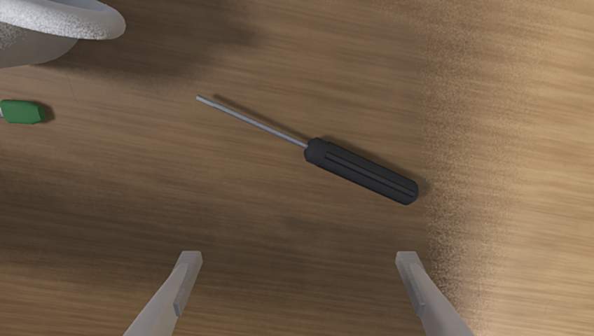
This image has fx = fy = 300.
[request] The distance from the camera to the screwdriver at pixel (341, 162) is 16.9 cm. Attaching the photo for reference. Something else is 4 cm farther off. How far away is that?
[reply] 20.9 cm.
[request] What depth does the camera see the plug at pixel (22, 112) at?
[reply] About 16.7 cm.
